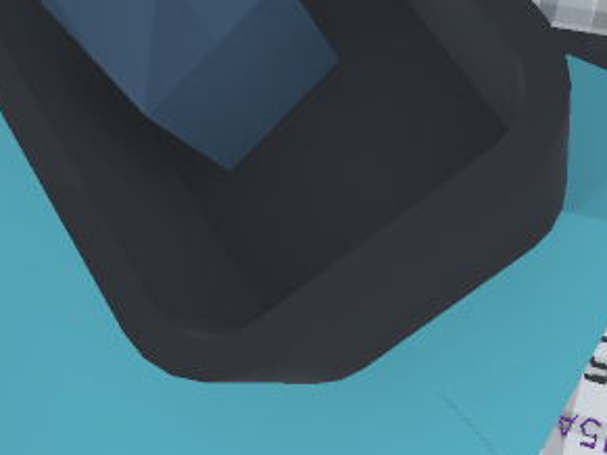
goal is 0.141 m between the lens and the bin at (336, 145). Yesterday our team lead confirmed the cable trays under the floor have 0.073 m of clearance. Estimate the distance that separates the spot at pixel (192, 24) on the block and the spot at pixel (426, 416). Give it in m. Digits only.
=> 0.091
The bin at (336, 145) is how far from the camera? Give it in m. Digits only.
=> 0.169
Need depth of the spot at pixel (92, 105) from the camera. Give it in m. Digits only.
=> 0.159
